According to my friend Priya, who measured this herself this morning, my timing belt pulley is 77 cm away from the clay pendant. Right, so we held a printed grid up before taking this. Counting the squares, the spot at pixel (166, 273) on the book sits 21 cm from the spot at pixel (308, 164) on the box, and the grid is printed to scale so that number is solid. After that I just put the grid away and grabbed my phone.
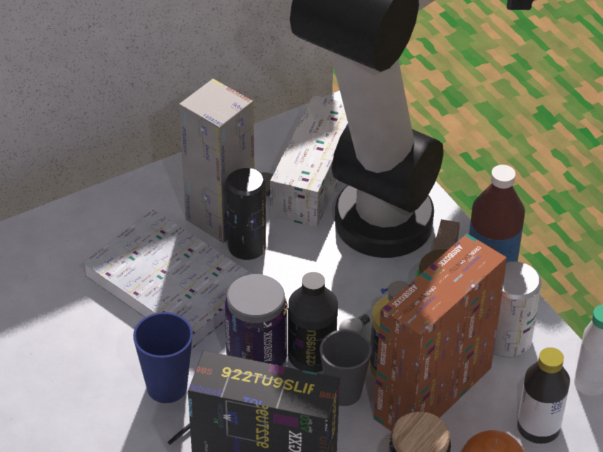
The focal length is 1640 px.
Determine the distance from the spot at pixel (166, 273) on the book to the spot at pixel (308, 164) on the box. 21 cm
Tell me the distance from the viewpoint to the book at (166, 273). 180 cm
